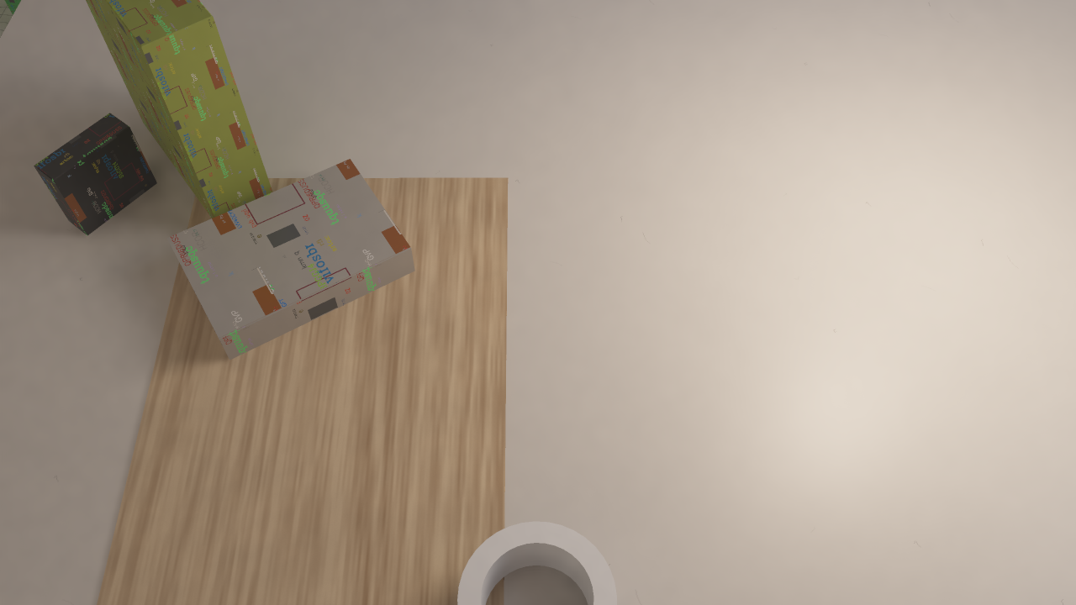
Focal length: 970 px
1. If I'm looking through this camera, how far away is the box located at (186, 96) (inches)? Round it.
Approximately 30 in.
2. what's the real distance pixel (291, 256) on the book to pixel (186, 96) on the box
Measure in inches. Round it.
Around 6 in, point to point.
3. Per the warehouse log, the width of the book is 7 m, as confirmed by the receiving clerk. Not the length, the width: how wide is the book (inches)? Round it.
About 7 in, going by the photo. Is 7 m a typo?
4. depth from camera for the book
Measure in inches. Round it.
It's 32 in away.
